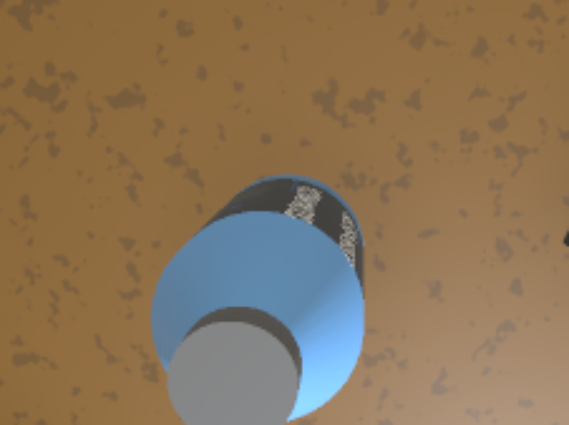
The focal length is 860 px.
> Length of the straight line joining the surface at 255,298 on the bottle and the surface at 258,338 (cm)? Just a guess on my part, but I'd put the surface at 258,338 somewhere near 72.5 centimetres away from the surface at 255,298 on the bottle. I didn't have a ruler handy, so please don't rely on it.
2.1
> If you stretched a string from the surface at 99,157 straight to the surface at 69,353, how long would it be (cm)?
8.3
